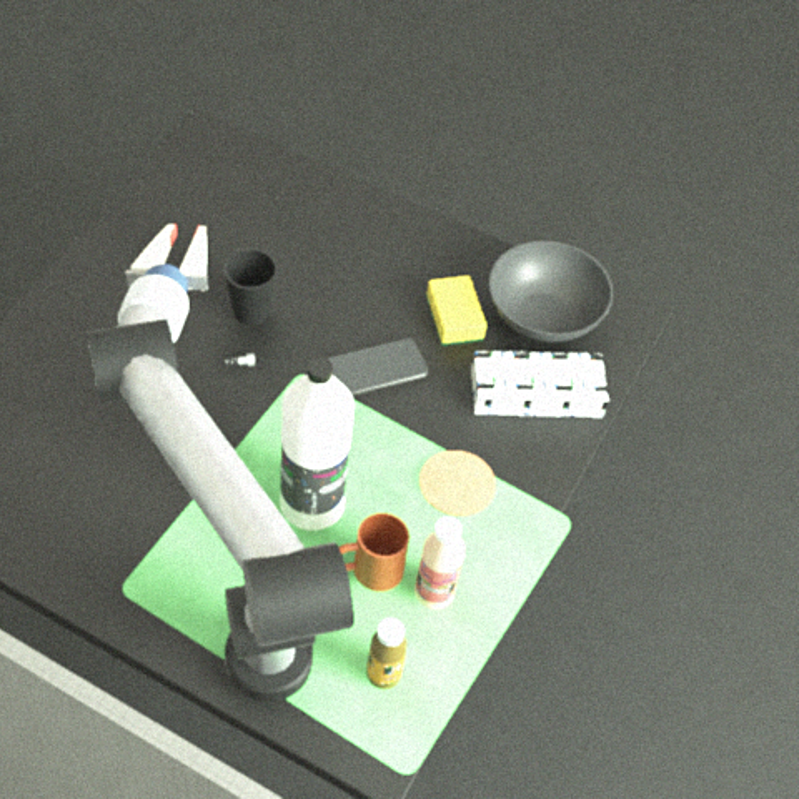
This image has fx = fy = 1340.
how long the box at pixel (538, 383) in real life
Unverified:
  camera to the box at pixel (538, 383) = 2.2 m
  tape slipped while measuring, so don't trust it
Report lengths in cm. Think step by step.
Distance from the camera ≈ 191.3 cm
Edge pixels: (473, 382), (604, 385)
Span in pixels = √((604 - 473)² + (385 - 382)²) = 131 px
Real span = distance from the camera × span in pixels / focal length = 191.3 × 131 / 1340 = 18.7 cm
